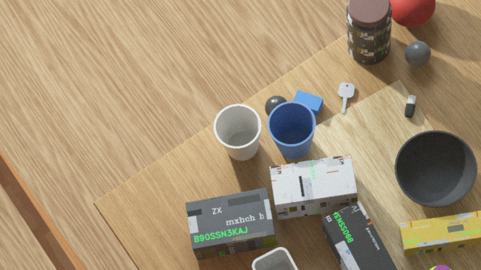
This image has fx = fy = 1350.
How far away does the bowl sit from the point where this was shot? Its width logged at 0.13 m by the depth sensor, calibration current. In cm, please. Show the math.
Actual size ≈ 13.0 cm (your figure)
Opposite edges: (407, 140), (464, 197)
Size in pixels = sqrt((464 - 407)^2 + (197 - 140)^2) = 81 px
Distance from the camera = focal length * actual size / size in pixels = 1350 * 13.0 / 81 = 216.7 cm
